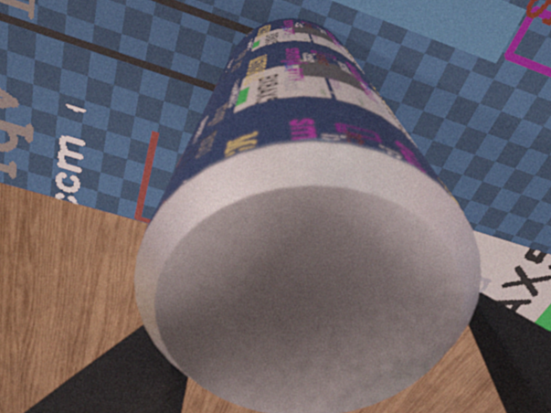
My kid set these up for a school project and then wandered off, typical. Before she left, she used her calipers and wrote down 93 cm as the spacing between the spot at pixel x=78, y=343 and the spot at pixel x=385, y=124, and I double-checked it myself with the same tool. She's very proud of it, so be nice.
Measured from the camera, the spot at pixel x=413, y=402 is 93 cm away.
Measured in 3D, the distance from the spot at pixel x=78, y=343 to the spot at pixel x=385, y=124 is 93 cm.
